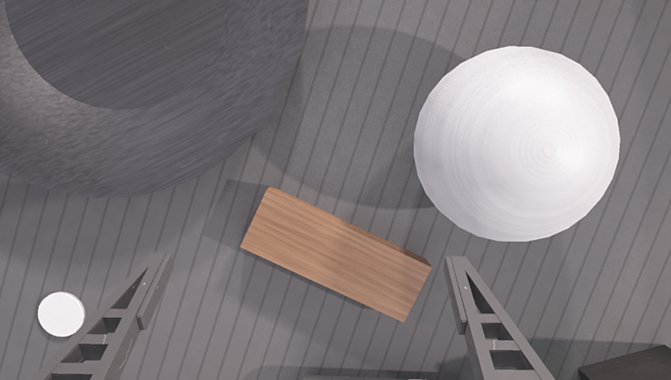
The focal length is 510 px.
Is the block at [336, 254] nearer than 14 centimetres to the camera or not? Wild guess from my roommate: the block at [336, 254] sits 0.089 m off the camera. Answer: no
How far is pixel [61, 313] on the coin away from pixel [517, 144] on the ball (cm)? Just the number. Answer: 19.5
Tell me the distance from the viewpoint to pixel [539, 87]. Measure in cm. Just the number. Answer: 14.9
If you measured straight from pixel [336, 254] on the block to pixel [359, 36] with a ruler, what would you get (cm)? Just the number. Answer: 8.8
